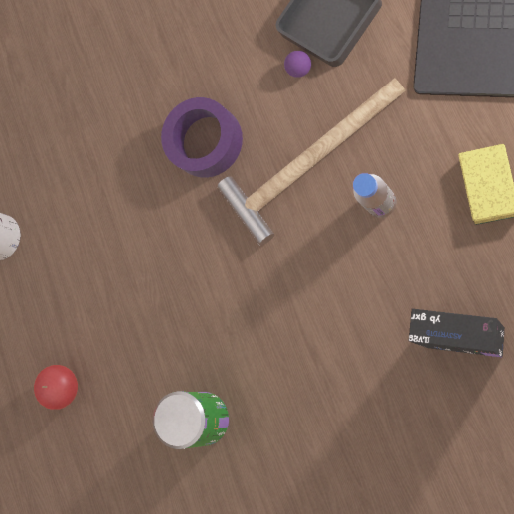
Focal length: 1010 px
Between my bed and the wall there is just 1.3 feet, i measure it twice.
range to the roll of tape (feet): 5
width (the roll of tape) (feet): 0.4
